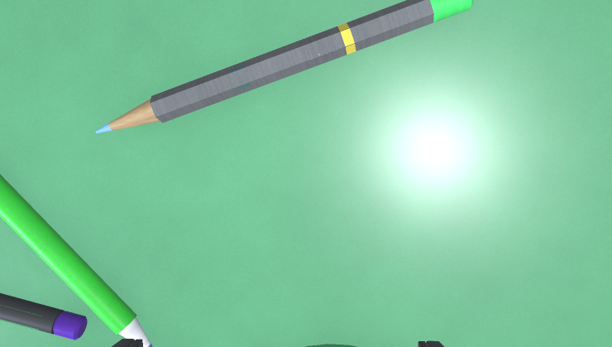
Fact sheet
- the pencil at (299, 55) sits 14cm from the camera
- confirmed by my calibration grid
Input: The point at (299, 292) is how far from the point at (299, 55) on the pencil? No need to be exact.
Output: 8cm
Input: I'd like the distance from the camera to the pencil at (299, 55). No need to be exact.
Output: 14cm
